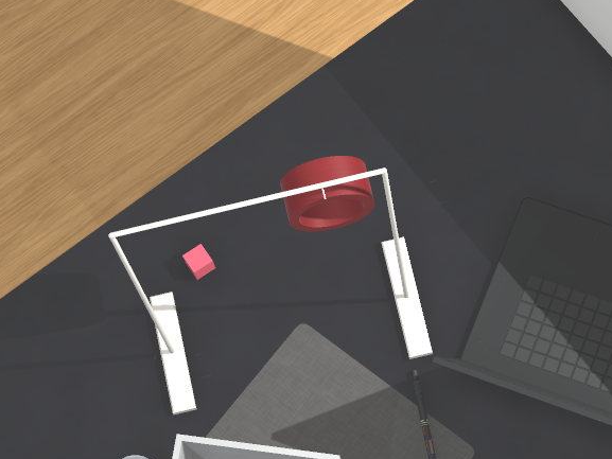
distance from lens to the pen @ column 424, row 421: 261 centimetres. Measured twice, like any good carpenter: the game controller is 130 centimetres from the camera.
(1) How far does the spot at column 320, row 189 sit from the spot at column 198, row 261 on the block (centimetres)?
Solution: 40 centimetres
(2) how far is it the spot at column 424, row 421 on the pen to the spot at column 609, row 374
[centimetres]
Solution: 22 centimetres
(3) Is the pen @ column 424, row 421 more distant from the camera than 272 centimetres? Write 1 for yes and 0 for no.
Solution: 0
